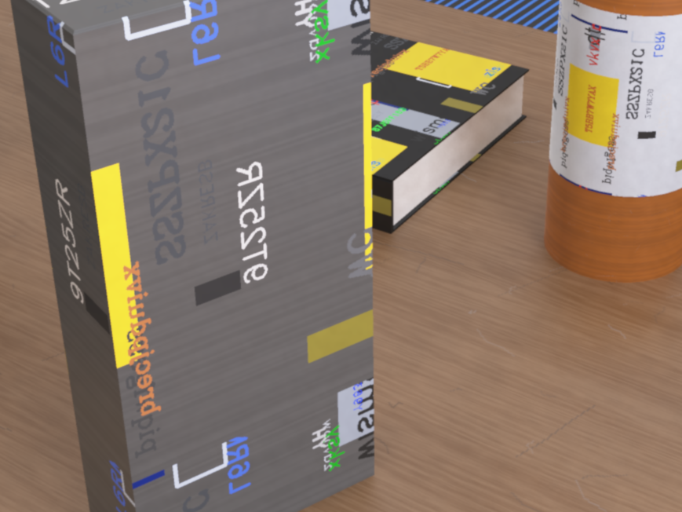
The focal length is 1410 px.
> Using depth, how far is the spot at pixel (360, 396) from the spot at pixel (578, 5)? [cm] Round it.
~17 cm
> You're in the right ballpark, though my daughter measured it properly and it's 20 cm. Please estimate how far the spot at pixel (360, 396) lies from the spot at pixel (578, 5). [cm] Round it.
20 cm
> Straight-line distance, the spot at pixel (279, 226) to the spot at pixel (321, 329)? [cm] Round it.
~5 cm
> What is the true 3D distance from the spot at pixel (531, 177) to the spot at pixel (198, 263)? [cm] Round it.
~33 cm
